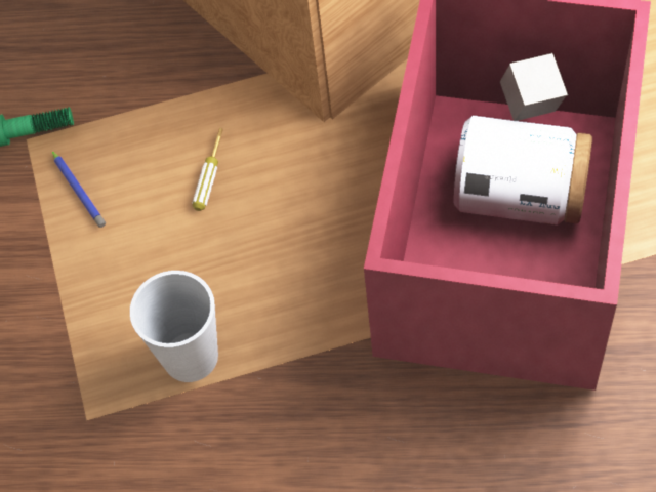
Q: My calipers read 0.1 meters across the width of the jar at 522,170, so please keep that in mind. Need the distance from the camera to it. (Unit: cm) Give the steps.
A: True span = 10.0 cm (from the question)
Opposite edges: (457, 162), (587, 179)
Span in pixels = sqrt((587 - 457)**2 + (179 - 162)**2) = 131 px
Focal length ~ 1390 px
Depth = focal length * true span / span in pixels = 1390 * 10.0 / 131 = 106.1 cm
